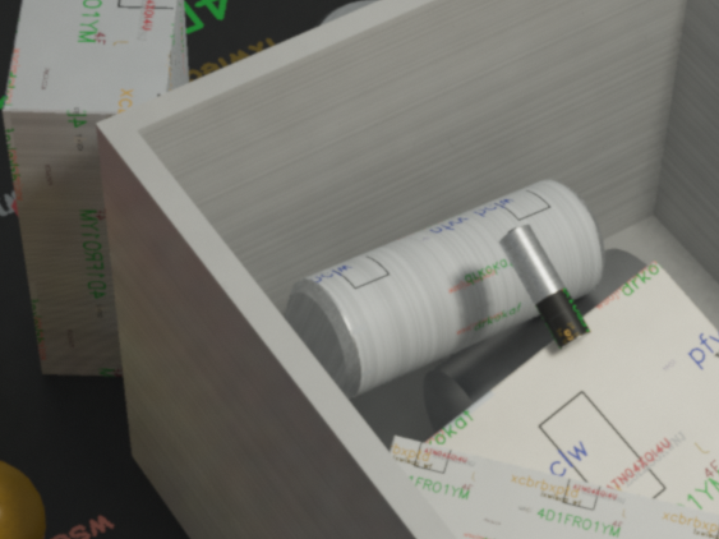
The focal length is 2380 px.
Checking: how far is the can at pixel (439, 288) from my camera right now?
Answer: 97.8 cm
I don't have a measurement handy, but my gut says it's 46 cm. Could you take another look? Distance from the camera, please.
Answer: 97.8 cm
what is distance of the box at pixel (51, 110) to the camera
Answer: 98 cm
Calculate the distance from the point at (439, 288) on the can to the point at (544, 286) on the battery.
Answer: 5.7 cm
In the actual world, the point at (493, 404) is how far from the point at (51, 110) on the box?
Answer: 21.9 cm
